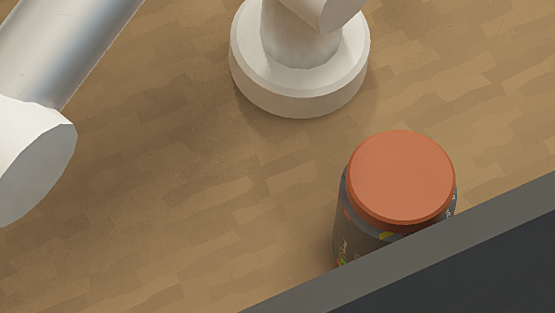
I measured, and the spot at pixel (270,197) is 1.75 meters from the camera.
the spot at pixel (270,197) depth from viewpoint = 1.75 meters
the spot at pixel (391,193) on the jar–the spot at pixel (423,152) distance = 0.03 meters
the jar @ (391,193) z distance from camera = 1.65 meters
